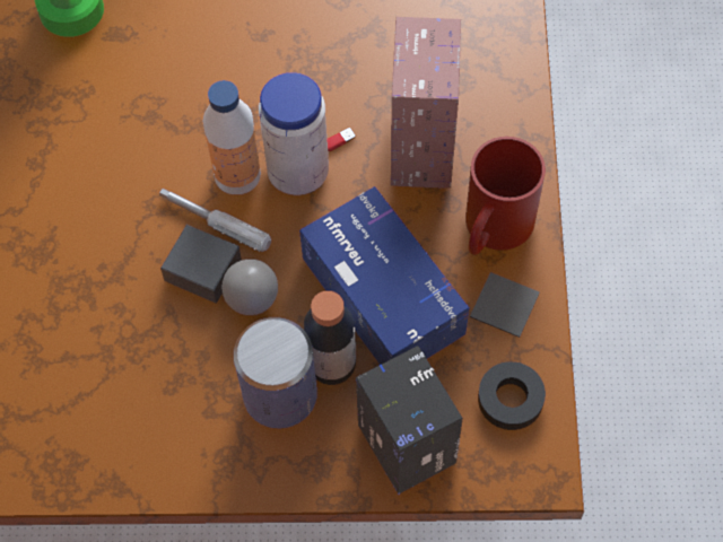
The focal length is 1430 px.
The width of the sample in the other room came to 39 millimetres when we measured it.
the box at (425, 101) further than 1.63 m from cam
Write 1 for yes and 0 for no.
0
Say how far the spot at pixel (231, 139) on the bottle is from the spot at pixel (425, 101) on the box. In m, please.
Approx. 0.2 m
